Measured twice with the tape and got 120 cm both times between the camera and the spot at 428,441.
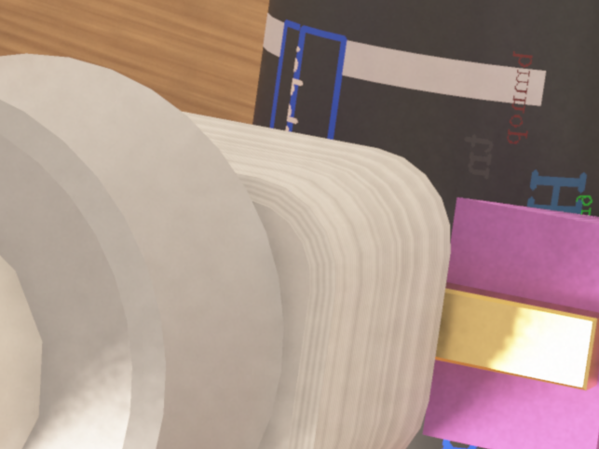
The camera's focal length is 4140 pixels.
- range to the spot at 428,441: 120 cm
